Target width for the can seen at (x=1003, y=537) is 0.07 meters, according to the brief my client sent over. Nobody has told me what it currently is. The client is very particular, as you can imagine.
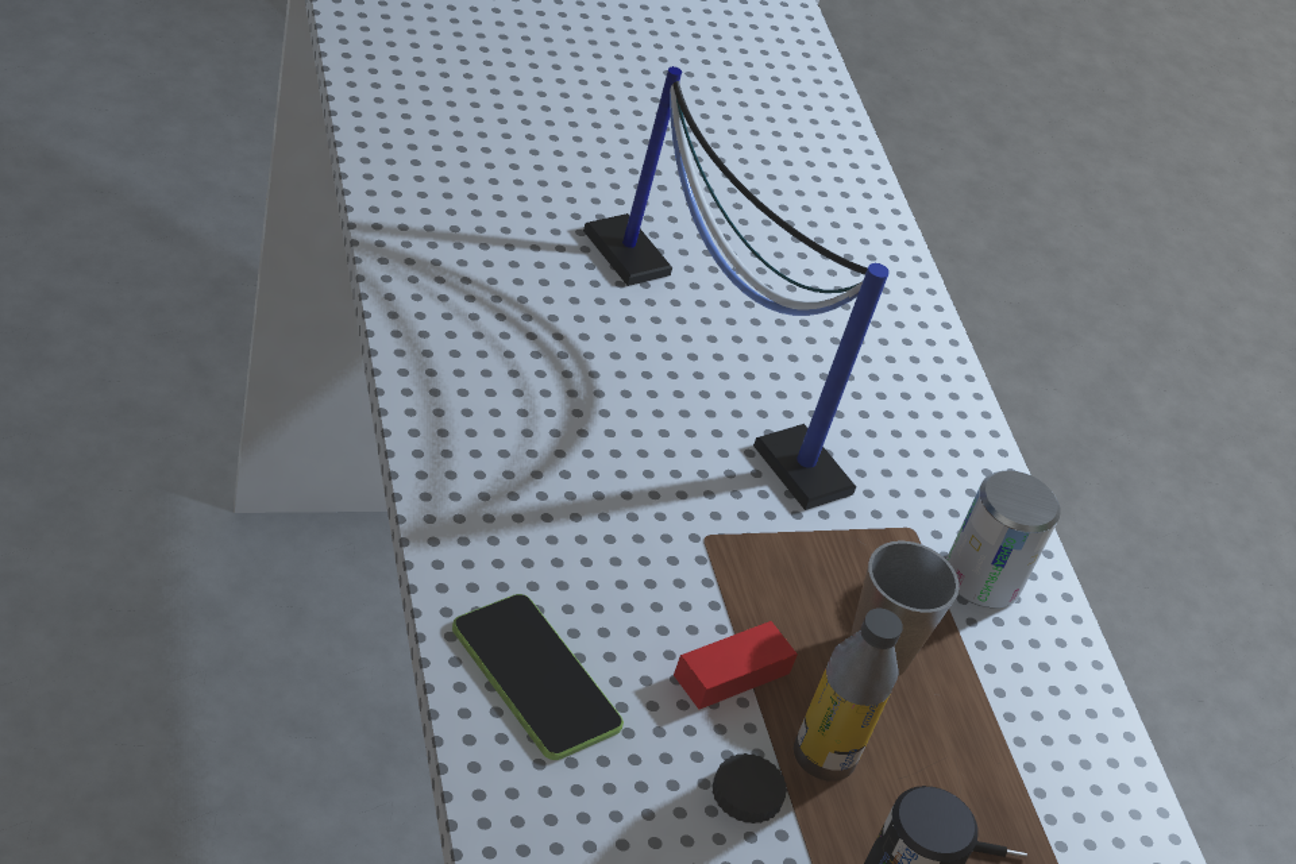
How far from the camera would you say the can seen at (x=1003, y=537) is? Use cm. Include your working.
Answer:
Physical span ≈ 7.3 cm
Opposite edges: (964, 520), (1039, 558)
Apparent span = √((1039 − 964)² + (558 − 520)²) = 84 px
Focal length ≈ 2070 px
Depth = focal length × physical span ÷ apparent span = 2070 × 7.3 ÷ 84 = 179.9 cm
